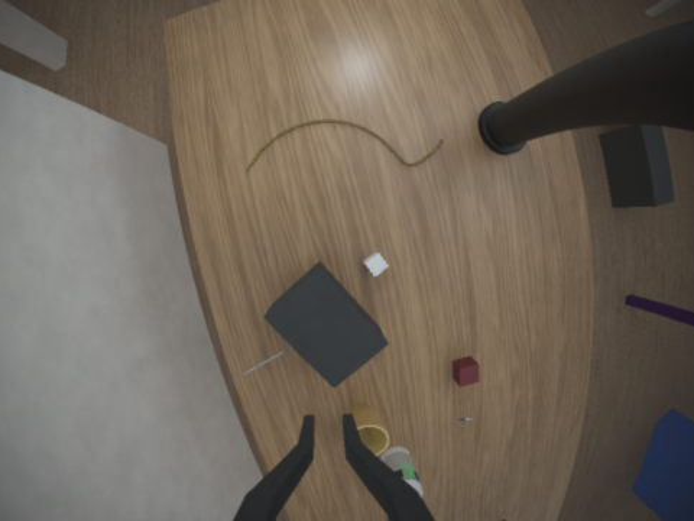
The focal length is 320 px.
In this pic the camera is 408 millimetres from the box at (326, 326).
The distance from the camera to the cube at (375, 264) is 460 millimetres.
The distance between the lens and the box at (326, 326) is 408 millimetres.
